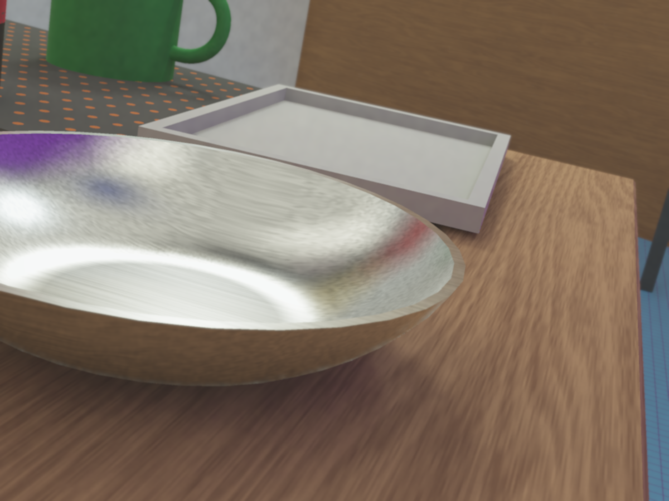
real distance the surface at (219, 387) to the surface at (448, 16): 4231 mm
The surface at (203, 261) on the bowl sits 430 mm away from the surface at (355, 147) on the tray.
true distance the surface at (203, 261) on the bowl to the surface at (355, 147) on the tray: 430 mm
